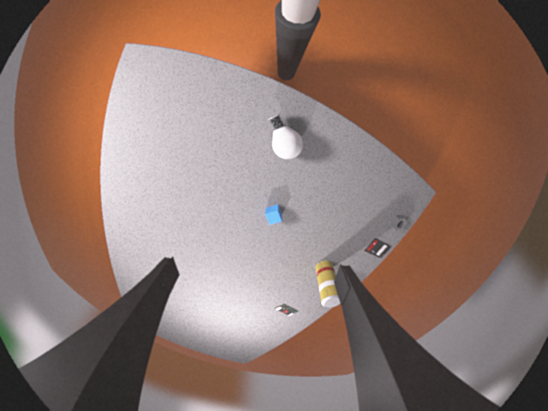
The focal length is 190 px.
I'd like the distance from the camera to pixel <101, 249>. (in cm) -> 145.9 cm
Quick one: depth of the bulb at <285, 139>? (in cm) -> 31.8 cm
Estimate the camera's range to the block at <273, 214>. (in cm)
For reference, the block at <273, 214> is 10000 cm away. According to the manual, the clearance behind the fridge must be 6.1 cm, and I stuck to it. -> About 41.7 cm, going by the photo. Is 10000 cm a typo?
